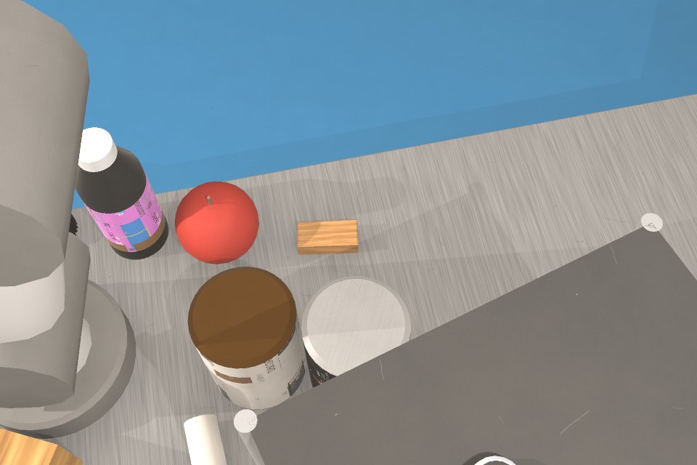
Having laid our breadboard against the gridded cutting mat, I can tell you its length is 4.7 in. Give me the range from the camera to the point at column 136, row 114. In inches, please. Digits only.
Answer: 66
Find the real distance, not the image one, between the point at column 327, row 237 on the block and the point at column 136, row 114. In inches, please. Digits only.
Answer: 44
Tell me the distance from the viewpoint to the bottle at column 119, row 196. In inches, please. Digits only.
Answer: 23.7
